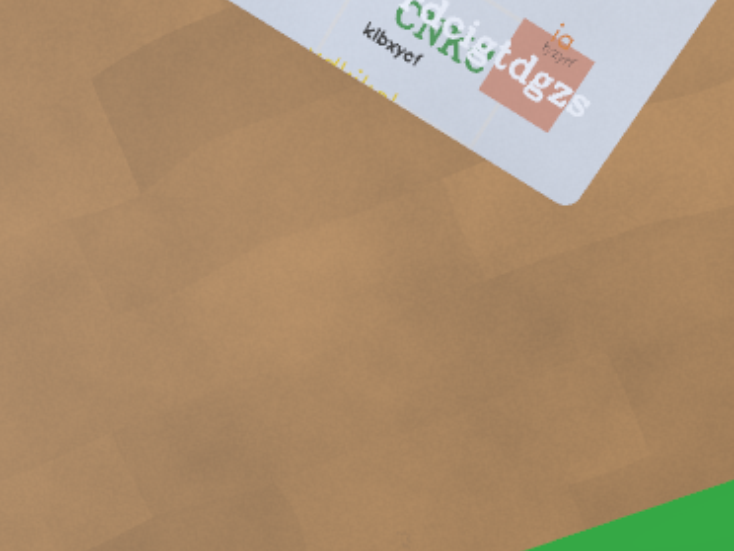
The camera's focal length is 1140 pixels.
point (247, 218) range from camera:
0.23 m
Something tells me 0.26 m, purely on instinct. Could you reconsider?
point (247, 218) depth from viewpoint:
0.23 m
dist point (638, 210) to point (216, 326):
0.09 m
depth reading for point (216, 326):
0.24 m
